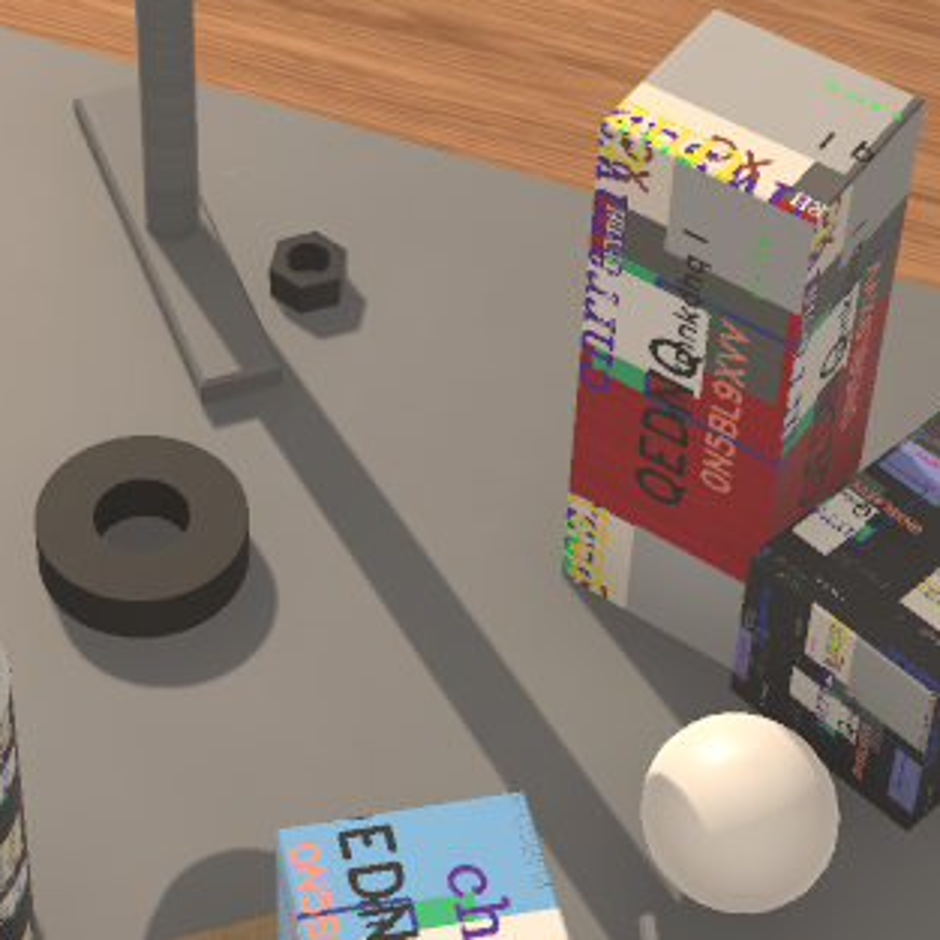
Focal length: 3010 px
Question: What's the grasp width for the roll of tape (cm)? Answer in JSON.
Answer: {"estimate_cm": 6.9}

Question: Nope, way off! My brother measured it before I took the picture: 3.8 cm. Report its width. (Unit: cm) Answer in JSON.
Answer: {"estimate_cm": 3.8}

